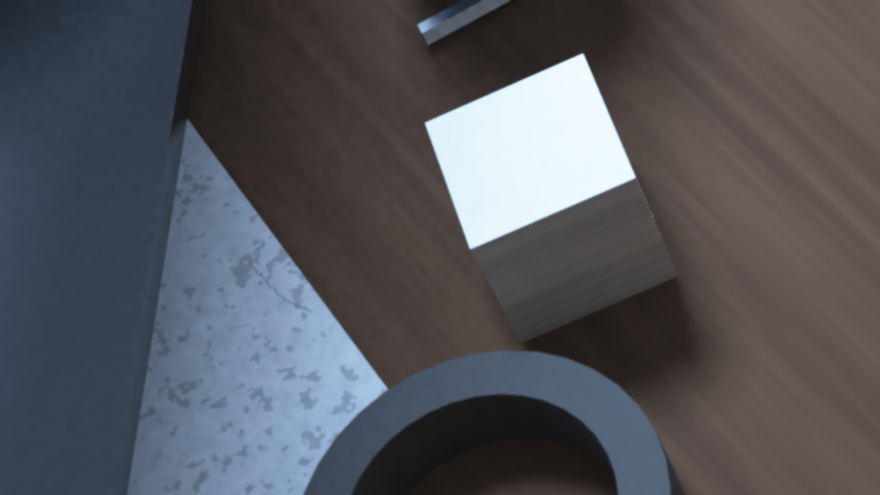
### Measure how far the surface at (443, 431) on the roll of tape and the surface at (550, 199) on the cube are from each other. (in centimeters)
About 7 cm

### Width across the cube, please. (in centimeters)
About 4.8 cm

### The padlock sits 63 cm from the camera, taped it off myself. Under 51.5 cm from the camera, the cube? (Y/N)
N

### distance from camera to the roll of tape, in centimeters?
About 66.2 cm

